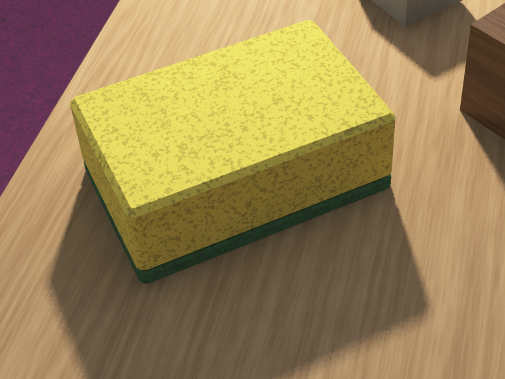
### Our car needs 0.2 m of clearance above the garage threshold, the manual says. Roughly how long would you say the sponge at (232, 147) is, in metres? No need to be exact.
0.1

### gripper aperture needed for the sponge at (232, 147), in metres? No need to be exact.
0.07

